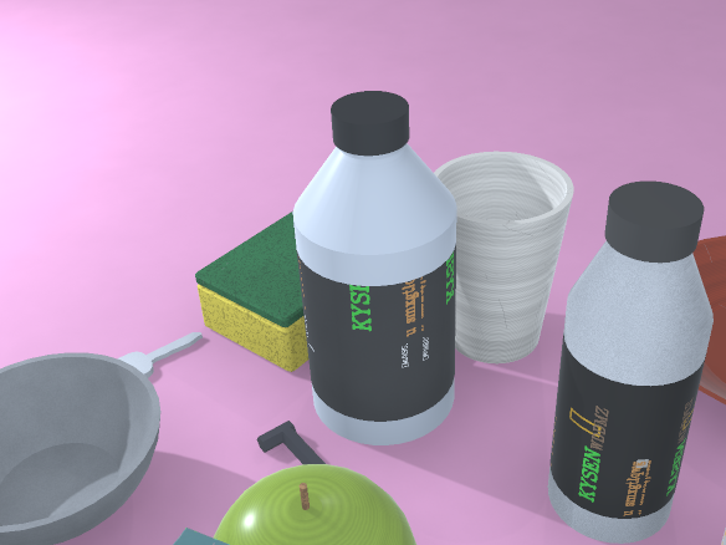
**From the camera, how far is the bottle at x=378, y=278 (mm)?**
Somewhere near 348 mm.

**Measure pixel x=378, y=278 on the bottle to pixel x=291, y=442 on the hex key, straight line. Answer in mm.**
Approximately 96 mm.

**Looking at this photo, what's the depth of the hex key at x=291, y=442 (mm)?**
I'd estimate 398 mm.

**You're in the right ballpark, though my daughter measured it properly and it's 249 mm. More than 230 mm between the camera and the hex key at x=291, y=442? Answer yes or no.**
Yes.

